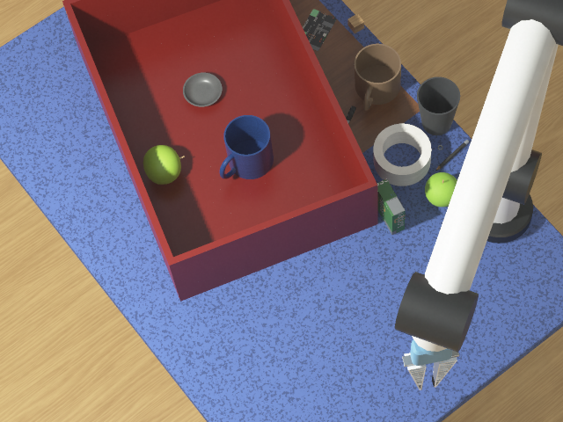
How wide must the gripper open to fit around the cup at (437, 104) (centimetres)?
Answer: 8 cm.
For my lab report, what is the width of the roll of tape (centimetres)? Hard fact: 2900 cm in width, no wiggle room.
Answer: About 11 cm, going by the photo. Is 2900 cm a typo?
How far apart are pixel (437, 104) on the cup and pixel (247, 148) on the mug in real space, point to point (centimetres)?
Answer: 38 cm.
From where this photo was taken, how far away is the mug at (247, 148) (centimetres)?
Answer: 303 cm.
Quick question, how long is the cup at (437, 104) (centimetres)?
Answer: 11 cm.
